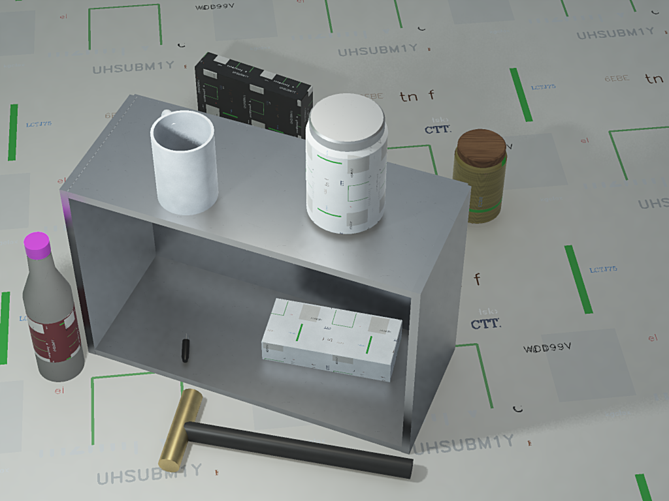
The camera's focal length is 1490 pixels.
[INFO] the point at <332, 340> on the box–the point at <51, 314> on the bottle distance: 0.35 m
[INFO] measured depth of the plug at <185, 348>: 1.92 m
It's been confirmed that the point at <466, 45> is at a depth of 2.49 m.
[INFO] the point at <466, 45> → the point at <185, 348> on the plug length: 0.8 m
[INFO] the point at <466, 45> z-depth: 2.49 m
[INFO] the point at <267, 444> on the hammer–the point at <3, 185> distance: 0.65 m
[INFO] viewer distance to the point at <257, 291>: 2.09 m
